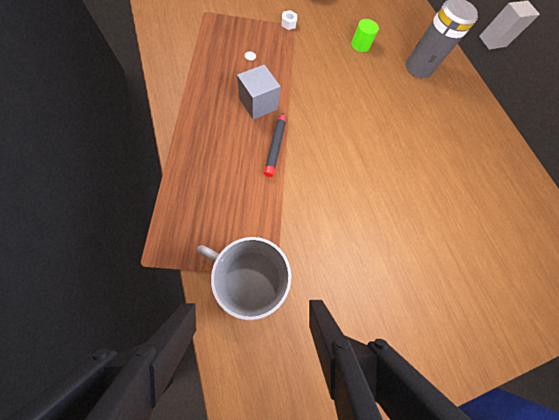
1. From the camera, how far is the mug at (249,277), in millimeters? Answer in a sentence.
Along the camera's viewing axis, the mug at (249,277) is 356 mm out.
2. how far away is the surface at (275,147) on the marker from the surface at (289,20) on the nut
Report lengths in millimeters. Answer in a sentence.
Measured in 3D, the distance from the surface at (289,20) on the nut to the surface at (275,147) on the marker is 326 mm.
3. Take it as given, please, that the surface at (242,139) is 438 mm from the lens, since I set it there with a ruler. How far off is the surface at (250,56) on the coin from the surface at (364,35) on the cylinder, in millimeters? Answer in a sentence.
The straight-line distance between the surface at (364,35) on the cylinder and the surface at (250,56) on the coin is 252 mm.
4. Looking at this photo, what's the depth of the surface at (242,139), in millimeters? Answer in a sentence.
The z-distance from the camera to the surface at (242,139) is 438 mm.
